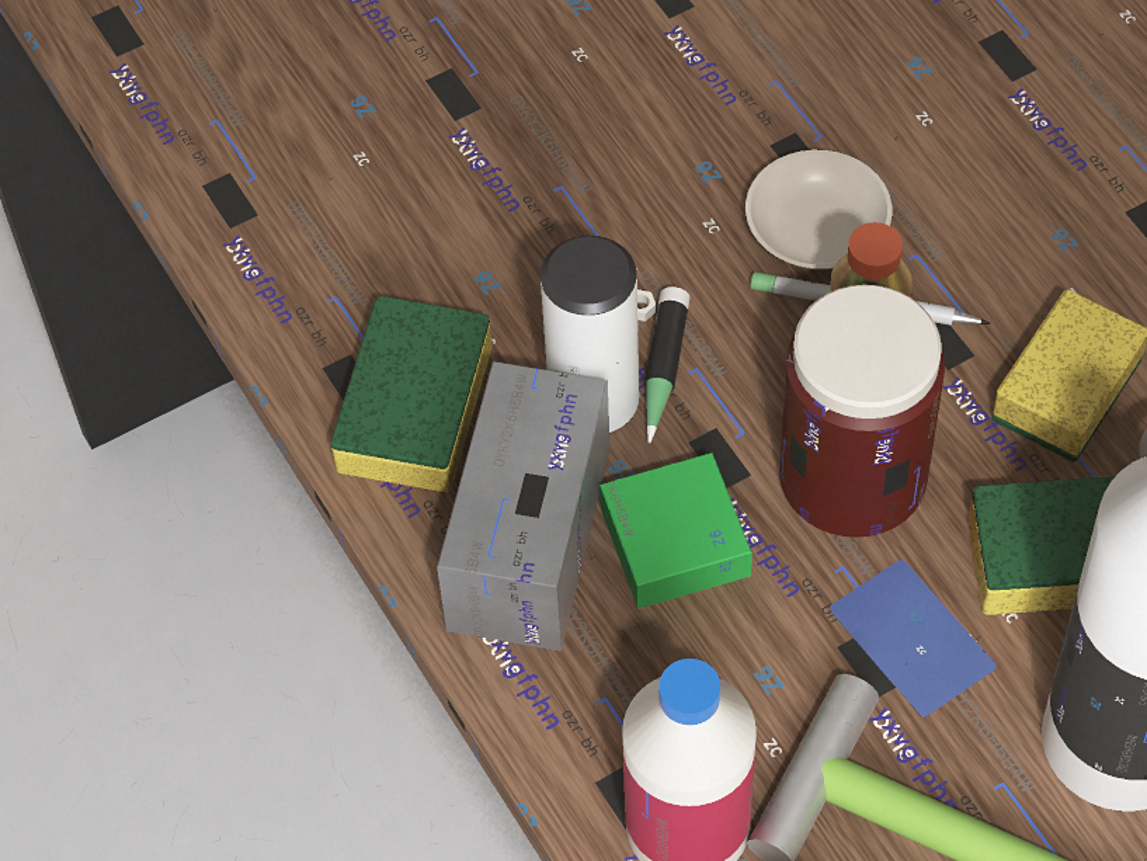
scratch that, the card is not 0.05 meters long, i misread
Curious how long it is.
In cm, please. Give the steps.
Depth ≈ 155.1 cm
Edges: (866, 583), (960, 692)
Apparent size = √((960 - 866)² + (692 - 583)²) = 144 px
Focal length ≈ 2760 px
Actual size = depth · apparent size / focal length = 155.1 · 144 / 2760 = 8.1 cm
